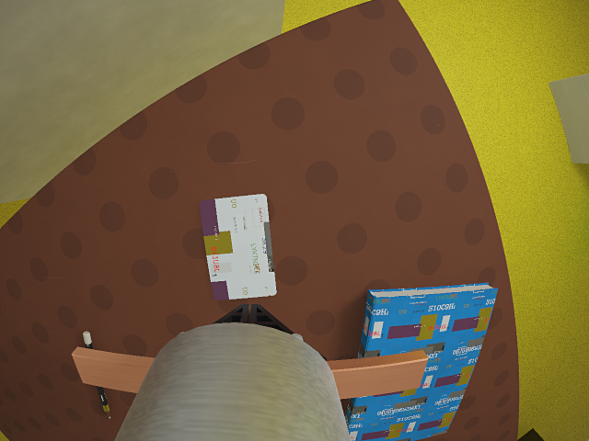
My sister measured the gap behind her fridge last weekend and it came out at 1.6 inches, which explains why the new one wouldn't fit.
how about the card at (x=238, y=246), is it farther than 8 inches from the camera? Yep.
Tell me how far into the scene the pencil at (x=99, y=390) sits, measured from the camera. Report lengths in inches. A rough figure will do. Approximately 10 inches.
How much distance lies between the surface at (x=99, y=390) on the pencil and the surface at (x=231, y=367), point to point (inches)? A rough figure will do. Approximately 12 inches.
